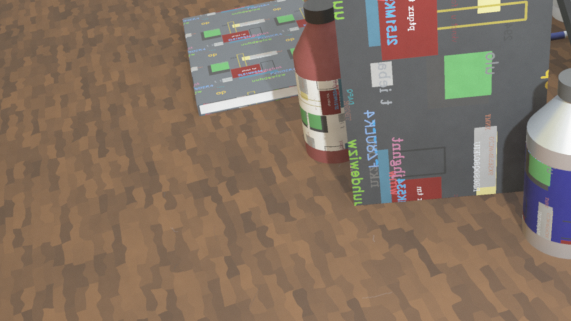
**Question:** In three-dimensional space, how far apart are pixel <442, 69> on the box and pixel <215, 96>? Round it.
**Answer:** approx. 32 centimetres

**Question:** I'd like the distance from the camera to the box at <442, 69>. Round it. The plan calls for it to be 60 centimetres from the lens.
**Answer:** approx. 62 centimetres

